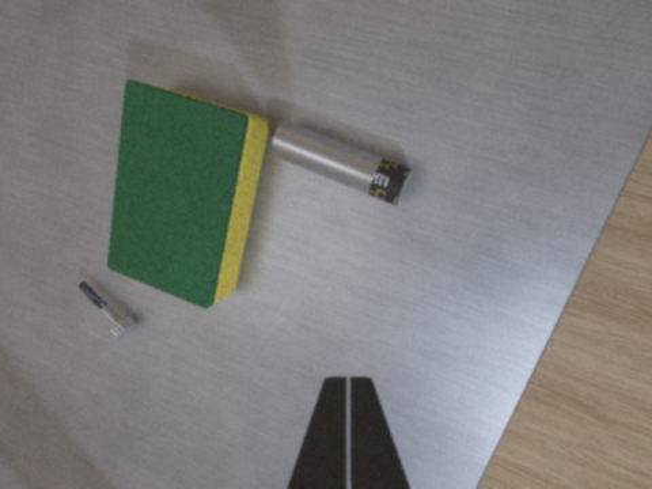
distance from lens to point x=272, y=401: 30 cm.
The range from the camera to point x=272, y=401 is 30 cm.
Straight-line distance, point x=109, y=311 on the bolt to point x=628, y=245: 125 cm.
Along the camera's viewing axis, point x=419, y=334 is 25 cm out.
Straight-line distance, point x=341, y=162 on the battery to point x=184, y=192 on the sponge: 10.2 cm.
